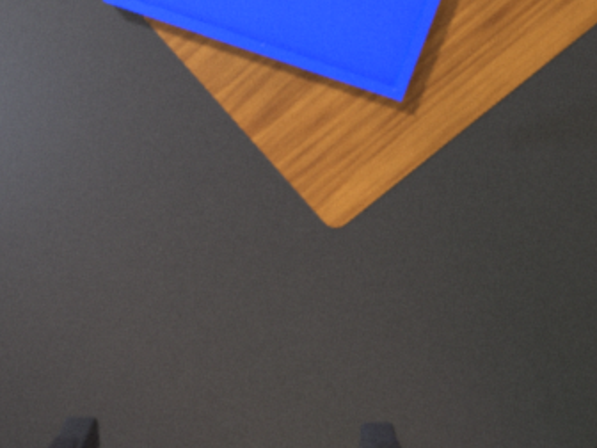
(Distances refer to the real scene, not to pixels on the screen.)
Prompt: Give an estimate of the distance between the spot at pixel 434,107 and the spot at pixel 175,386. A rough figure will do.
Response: It's about 24 cm.

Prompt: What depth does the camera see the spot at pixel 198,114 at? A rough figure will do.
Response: It's 37 cm away.

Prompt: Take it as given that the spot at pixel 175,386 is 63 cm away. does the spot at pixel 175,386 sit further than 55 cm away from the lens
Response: yes

